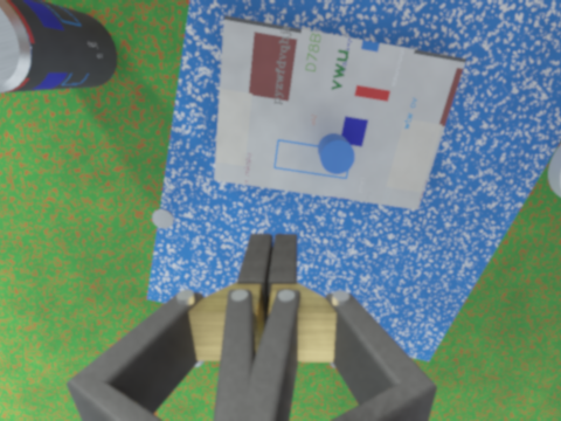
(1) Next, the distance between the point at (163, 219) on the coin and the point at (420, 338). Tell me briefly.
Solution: Around 384 mm, point to point.
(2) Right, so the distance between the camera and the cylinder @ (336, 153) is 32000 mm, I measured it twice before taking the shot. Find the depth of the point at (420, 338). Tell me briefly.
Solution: Maybe 453 mm.
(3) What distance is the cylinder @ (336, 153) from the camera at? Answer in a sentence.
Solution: I think there's been a mix-up: it looks like 294 mm, not 32000 mm.
